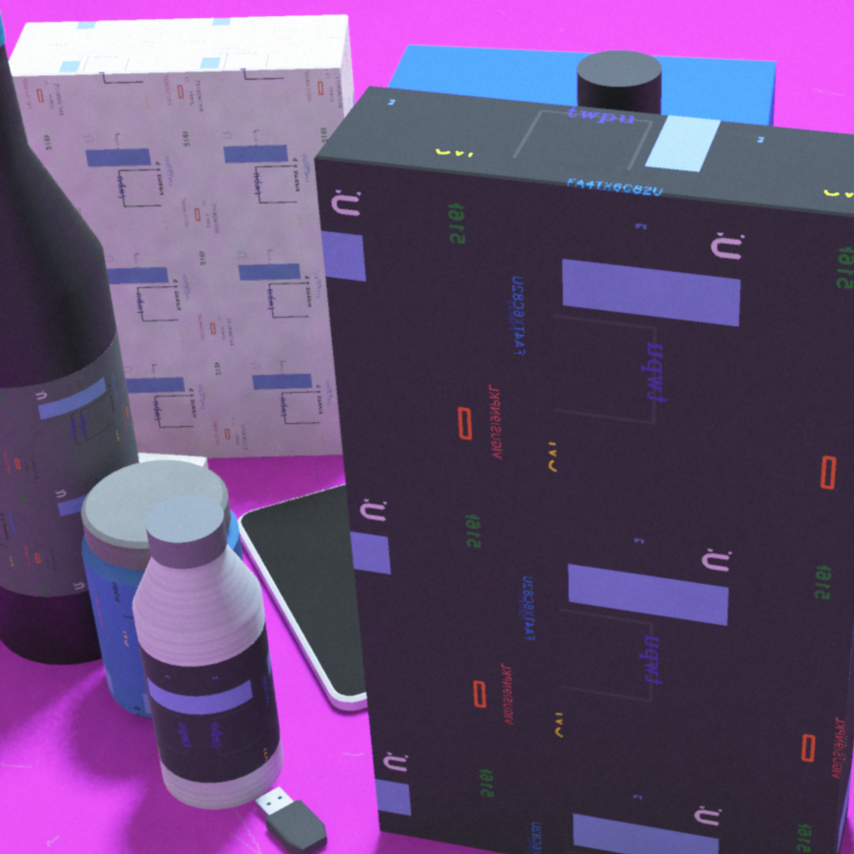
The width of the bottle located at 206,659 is 4.9 centimeters.
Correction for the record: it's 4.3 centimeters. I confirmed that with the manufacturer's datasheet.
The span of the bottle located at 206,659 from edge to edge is 4.3 centimeters.
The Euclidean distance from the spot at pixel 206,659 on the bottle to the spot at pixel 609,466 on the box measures 17.5 centimeters.
